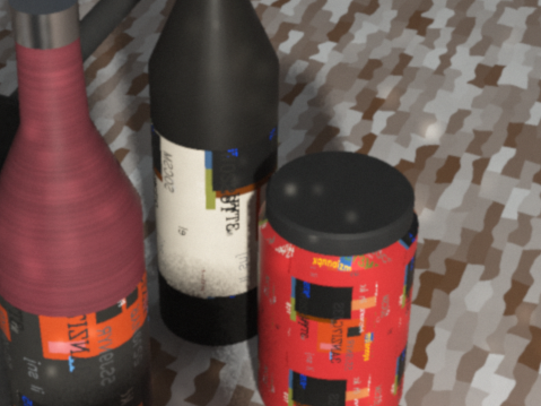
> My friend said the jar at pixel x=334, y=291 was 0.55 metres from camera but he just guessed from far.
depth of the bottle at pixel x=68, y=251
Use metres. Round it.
0.61
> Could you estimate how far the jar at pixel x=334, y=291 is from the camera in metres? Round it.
0.7
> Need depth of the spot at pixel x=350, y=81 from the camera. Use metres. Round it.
1.1
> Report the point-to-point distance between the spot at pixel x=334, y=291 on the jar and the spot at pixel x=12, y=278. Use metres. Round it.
0.17
